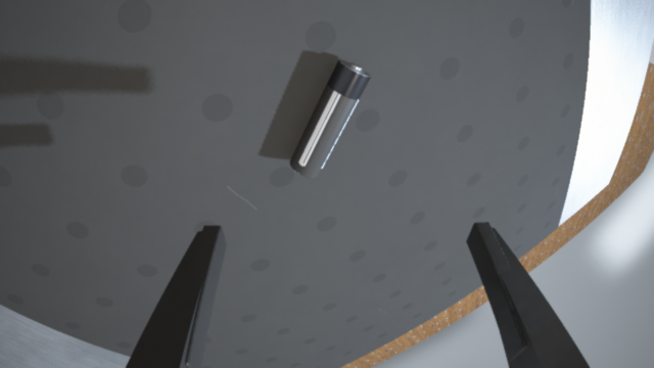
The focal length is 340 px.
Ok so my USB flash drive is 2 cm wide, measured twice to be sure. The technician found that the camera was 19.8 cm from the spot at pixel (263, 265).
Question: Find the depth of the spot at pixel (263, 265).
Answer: 19.8 cm.

